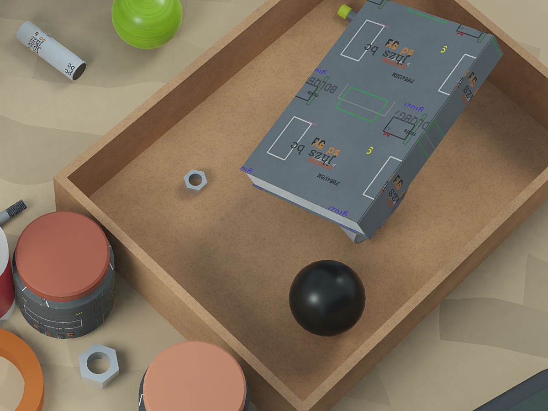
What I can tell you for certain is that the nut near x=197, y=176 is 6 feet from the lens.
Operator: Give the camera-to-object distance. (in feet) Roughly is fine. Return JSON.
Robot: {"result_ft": 6}
